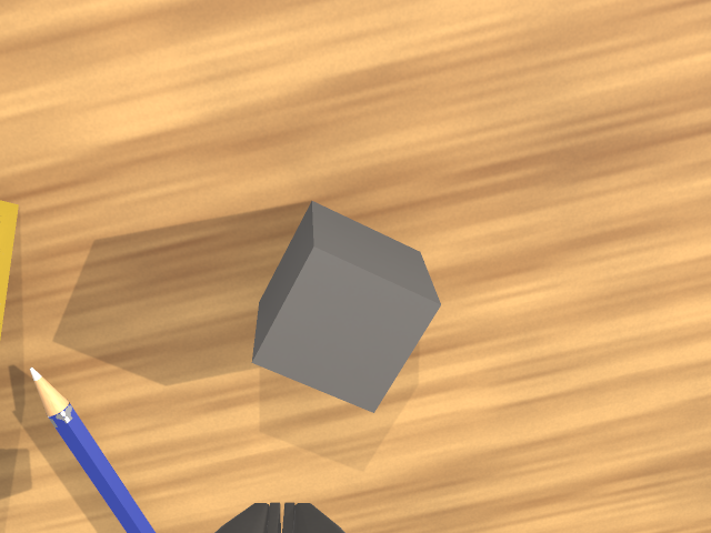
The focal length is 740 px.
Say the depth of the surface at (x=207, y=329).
187 millimeters
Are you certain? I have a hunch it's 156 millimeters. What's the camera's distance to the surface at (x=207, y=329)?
187 millimeters
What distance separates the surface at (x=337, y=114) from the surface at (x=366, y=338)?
51 millimeters
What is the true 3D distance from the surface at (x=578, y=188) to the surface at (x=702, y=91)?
34 millimeters
